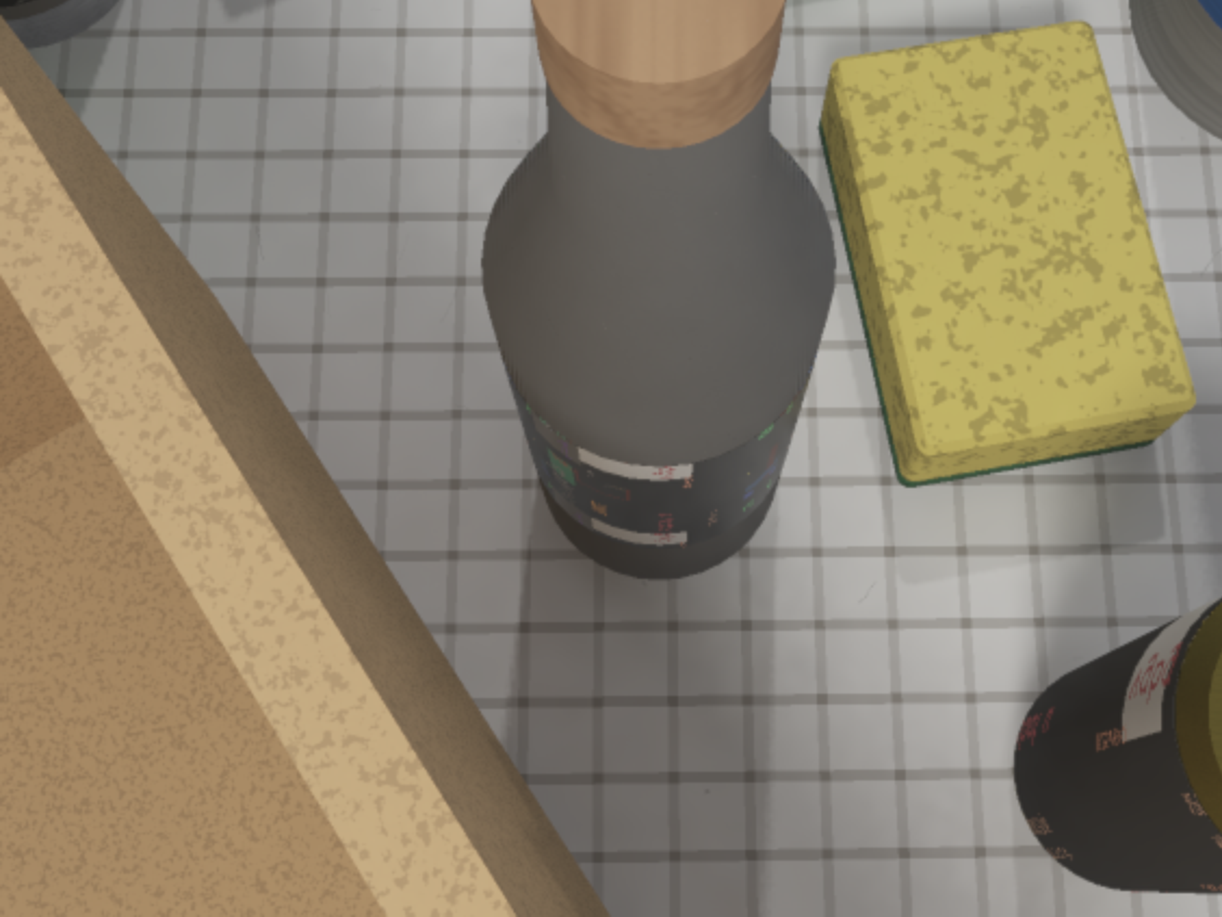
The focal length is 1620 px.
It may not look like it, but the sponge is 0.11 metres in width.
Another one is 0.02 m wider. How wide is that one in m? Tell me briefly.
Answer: Going by the figure you gave, it's 0.13 m.
